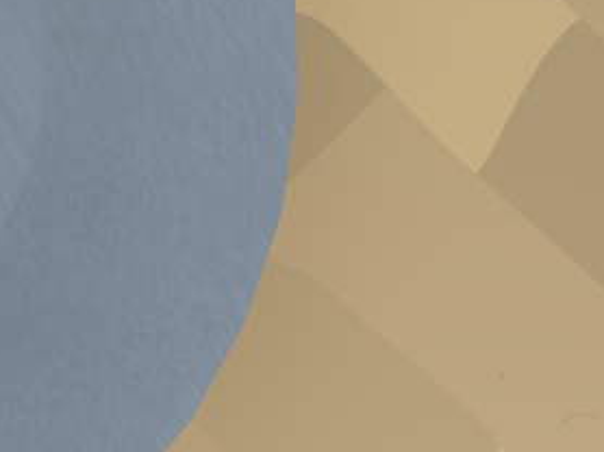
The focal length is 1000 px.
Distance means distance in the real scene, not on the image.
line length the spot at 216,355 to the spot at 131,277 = 0.8 inches.
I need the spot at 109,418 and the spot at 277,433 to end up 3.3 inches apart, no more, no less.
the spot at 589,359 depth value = 7.4 inches.
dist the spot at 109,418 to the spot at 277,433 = 1.4 inches.
